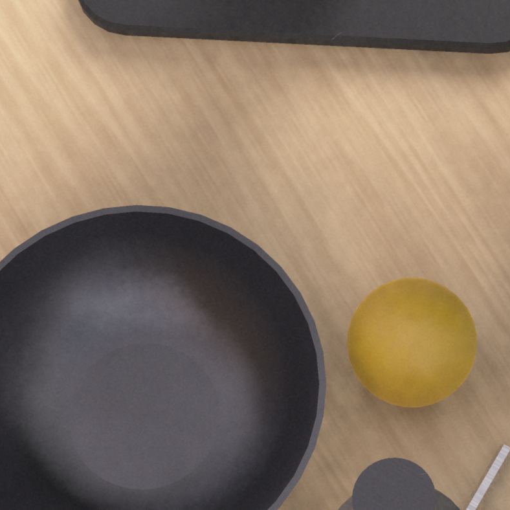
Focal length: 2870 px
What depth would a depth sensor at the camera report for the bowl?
It's about 1.27 m away.
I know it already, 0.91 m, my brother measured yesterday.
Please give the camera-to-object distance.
From what you told me, 0.91 m.
